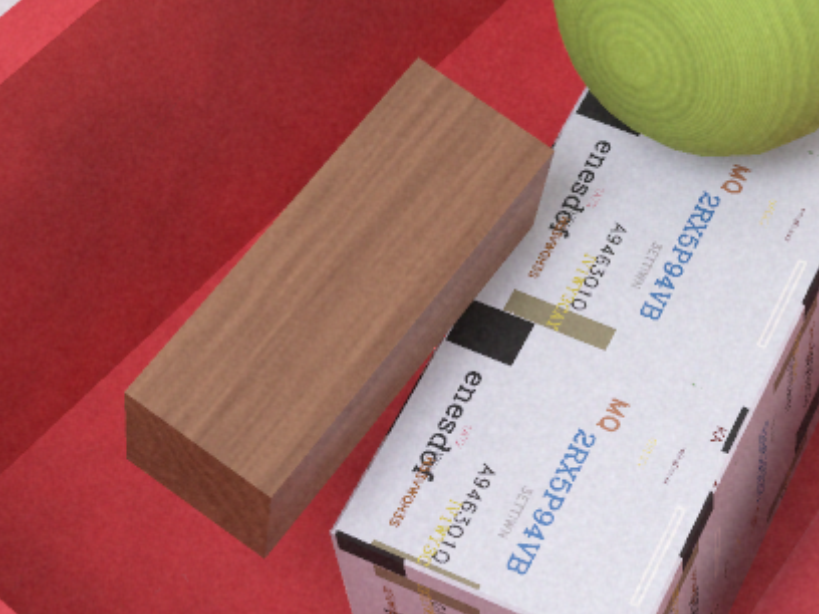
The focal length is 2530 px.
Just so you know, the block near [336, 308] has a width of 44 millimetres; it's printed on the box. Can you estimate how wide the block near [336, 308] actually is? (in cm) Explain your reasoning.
Real span = 4.4 cm (as stated)
There's nothing to calculate: the width is 4.4 cm.
